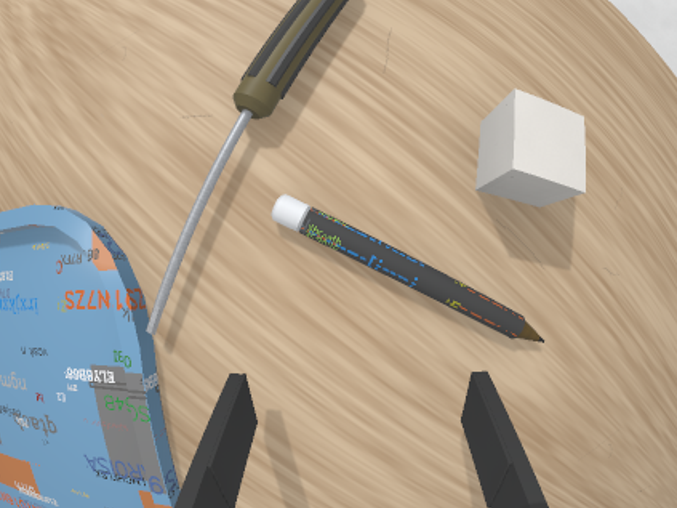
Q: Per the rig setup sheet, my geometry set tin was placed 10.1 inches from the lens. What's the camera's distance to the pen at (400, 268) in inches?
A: Its depth is about 4.3 inches.
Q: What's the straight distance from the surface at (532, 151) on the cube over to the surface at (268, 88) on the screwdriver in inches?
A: 3.3 inches
